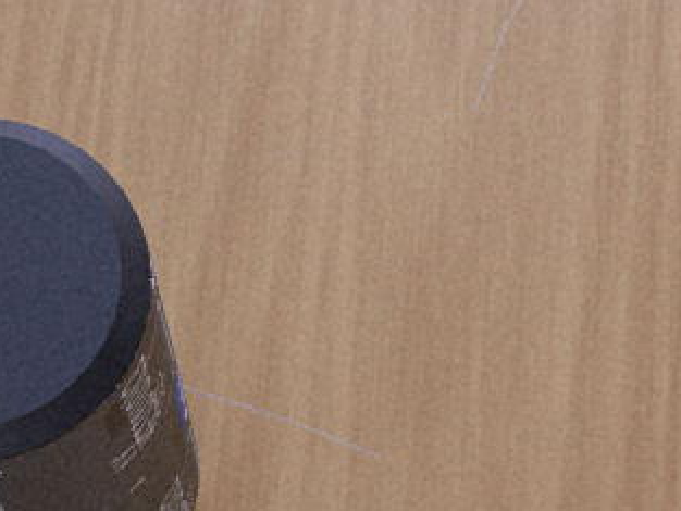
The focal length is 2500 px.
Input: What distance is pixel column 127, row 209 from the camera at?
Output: The range from the camera to pixel column 127, row 209 is 37.1 centimetres.
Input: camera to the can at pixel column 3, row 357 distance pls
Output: The can at pixel column 3, row 357 is at a depth of 36.1 centimetres.
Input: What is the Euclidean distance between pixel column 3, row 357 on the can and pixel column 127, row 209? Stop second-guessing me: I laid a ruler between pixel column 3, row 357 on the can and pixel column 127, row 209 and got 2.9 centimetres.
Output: Measured point to point, pixel column 3, row 357 on the can and pixel column 127, row 209 are 2.9 centimetres apart.
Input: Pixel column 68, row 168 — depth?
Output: The depth of pixel column 68, row 168 is 36.9 centimetres.
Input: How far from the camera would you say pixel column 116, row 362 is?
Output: In camera coordinates, pixel column 116, row 362 has a depth of 36.3 centimetres.
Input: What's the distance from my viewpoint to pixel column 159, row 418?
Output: The distance between the lens and pixel column 159, row 418 is 40.6 centimetres.
